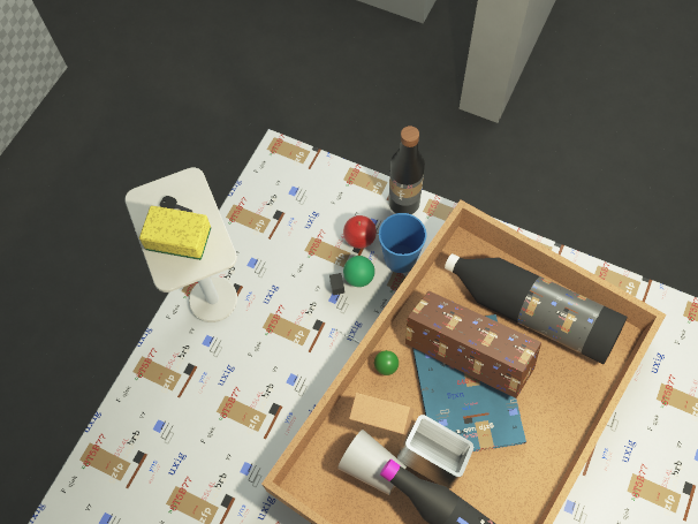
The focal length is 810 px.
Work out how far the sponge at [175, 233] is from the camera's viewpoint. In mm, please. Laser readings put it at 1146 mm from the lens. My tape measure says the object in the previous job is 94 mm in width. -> 1146 mm.
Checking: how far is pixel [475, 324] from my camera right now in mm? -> Approximately 1331 mm.
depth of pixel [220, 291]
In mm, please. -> Approximately 1456 mm.
